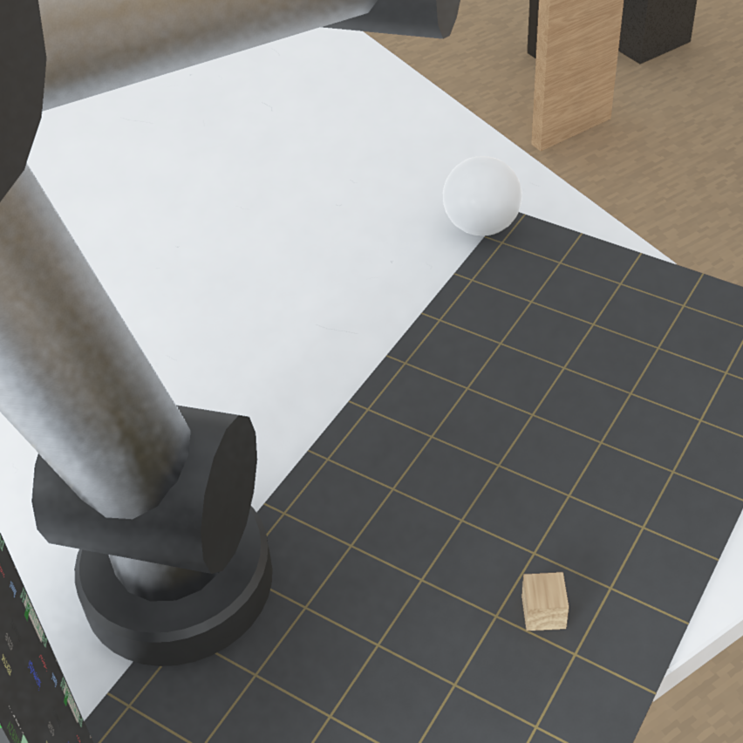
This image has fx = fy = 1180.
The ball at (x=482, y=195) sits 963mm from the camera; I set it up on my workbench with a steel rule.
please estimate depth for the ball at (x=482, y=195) 963mm
